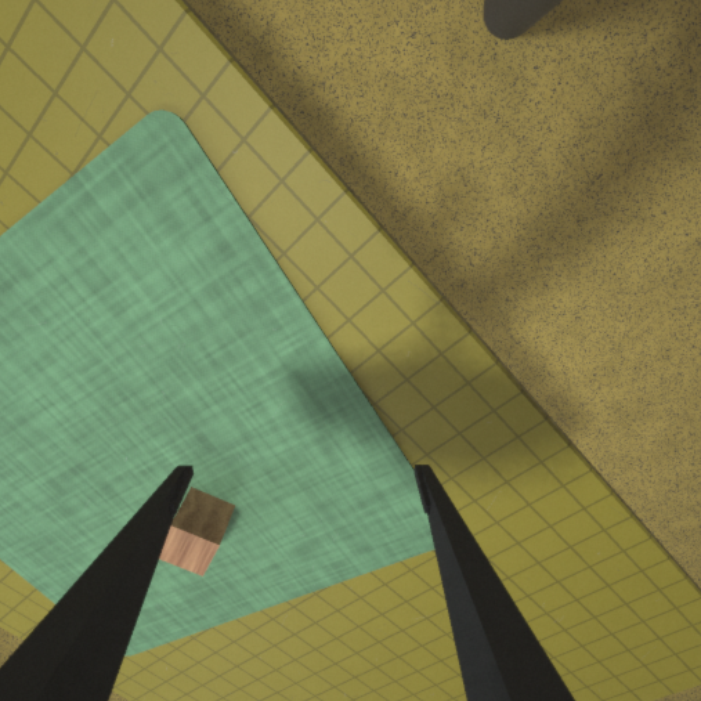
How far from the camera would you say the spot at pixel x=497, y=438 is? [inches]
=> 10.6
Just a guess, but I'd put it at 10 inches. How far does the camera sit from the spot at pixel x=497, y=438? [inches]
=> 10.6
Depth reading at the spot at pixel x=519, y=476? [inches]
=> 11
